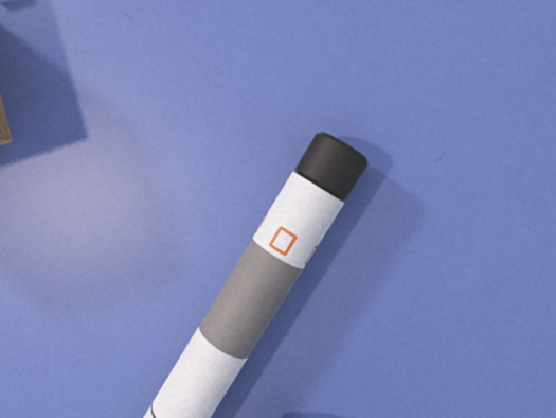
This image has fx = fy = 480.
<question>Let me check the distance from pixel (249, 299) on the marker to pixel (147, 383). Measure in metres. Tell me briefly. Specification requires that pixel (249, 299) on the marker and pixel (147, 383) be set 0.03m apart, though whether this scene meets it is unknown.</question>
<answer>They're about 0.044 m apart.</answer>
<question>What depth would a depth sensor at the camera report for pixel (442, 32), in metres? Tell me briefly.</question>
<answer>Approximately 0.12 m.</answer>
